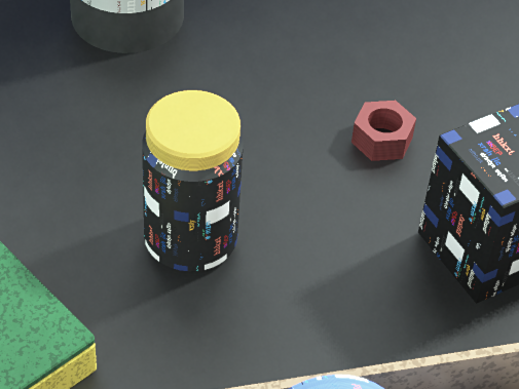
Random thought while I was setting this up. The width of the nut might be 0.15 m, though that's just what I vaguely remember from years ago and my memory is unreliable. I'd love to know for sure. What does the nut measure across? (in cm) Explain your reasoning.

Distance from the camera ≈ 95.2 cm
Opposite edges: (357, 117), (409, 143)
Span in pixels = √((409 − 357)² + (143 − 117)²) = 58 px
Focal length ≈ 1360 px
True span = distance from the camera × span in pixels / focal length = 95.2 × 58 / 1360 = 4.1 cm
